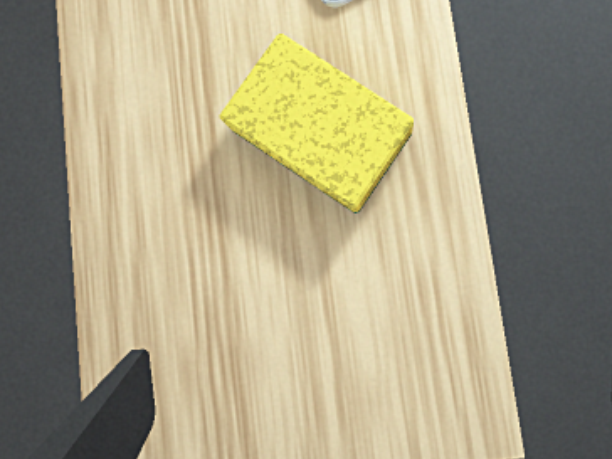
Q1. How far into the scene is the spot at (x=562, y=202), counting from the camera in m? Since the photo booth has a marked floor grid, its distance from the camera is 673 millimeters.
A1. 0.673 metres, going by the figure you gave.

